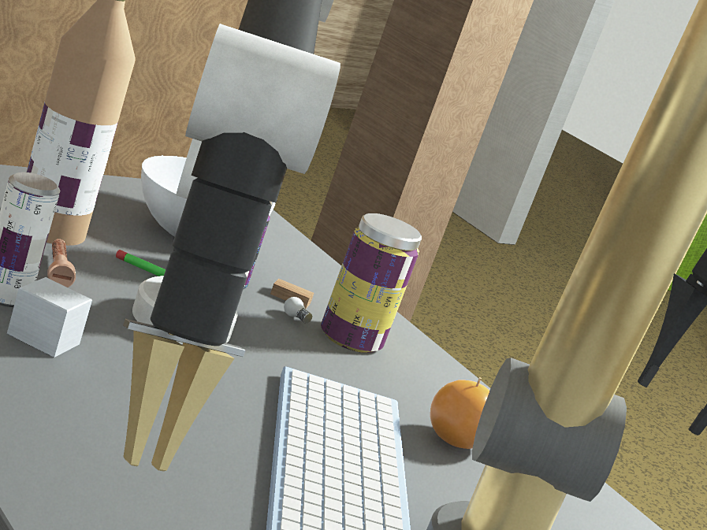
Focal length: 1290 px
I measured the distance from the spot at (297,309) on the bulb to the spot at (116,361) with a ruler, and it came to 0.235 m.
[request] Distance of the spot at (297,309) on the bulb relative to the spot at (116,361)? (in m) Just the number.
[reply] 0.235
